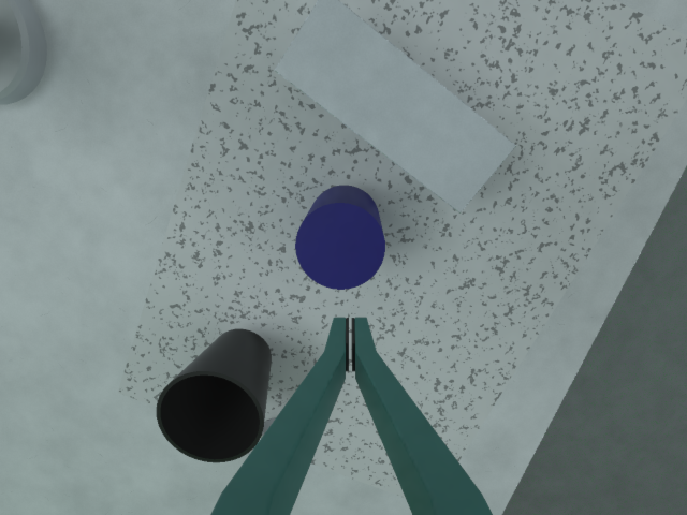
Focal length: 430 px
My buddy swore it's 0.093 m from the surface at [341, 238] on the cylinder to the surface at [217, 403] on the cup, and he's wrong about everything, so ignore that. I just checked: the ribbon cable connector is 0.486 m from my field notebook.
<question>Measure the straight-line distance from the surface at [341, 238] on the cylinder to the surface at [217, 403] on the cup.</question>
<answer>0.19 m</answer>
